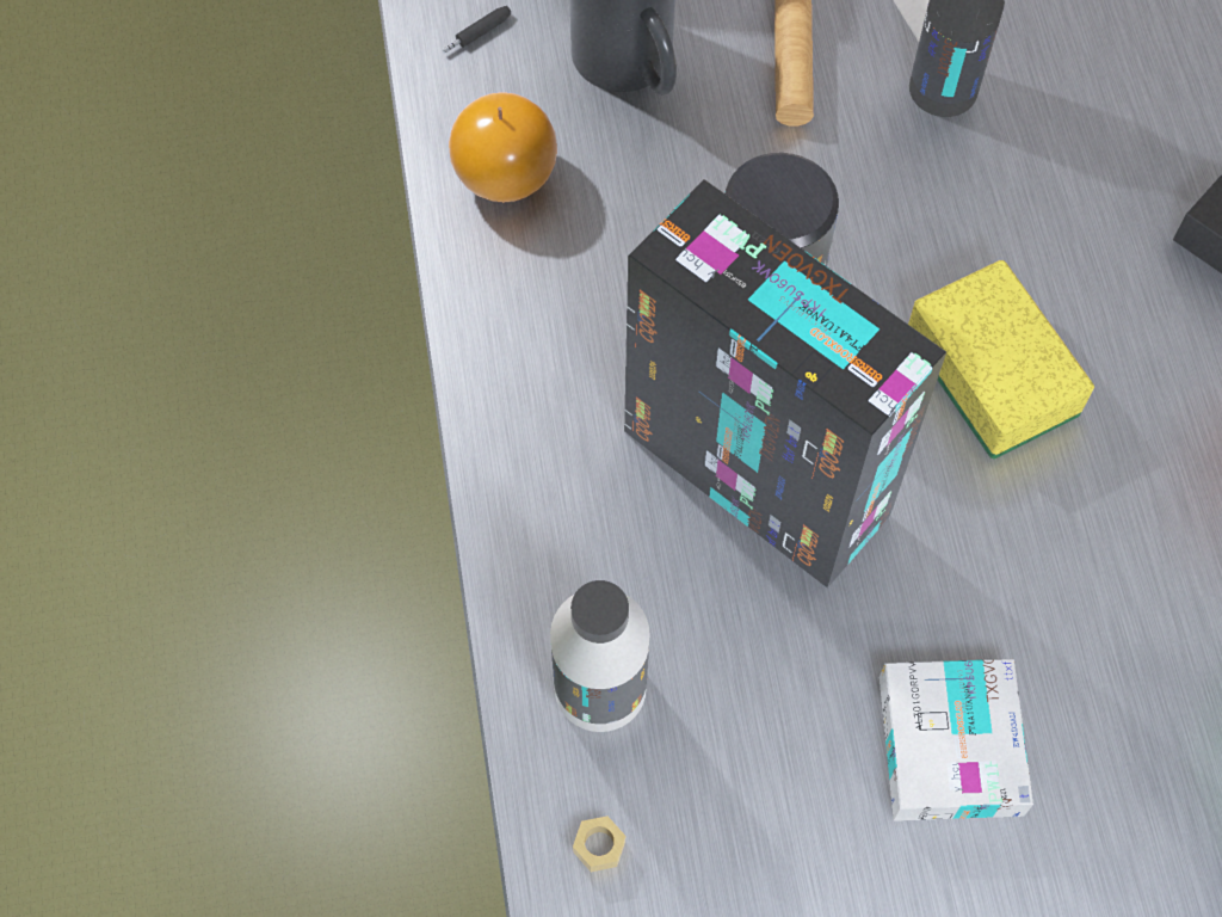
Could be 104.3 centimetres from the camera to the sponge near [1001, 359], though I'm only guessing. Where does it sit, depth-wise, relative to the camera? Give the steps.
Real span: about 7.4 cm
Edge pixels: (947, 392), (1049, 323)
Span in pixels = sqrt((1049 - 947)^2 + (392 - 323)^2) = 123 px
Focal length: about 1900 px
Distance from the camera = focal length * real span / span in pixels = 1900 * 7.4 / 123 = 114.3 cm
